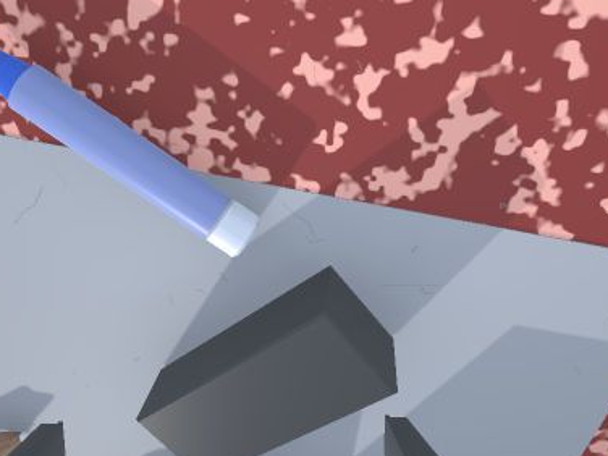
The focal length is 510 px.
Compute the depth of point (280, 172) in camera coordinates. roughly 15.9 cm
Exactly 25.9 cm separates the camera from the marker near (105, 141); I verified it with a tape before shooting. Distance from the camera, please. 25.9 cm
